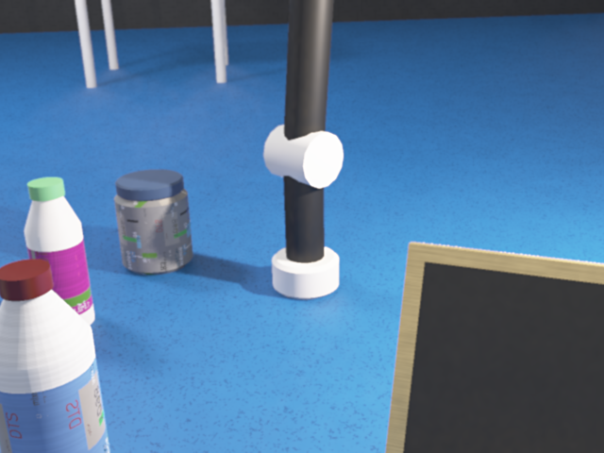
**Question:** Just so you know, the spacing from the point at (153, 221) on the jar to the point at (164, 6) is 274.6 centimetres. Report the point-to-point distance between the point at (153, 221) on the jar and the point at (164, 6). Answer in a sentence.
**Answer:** Between the point at (153, 221) on the jar and the point at (164, 6), the distance is 274.6 centimetres.

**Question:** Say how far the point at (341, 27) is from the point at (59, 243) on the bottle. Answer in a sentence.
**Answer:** The vector from the point at (59, 243) on the bottle to the point at (341, 27) has a length of 258.8 centimetres.

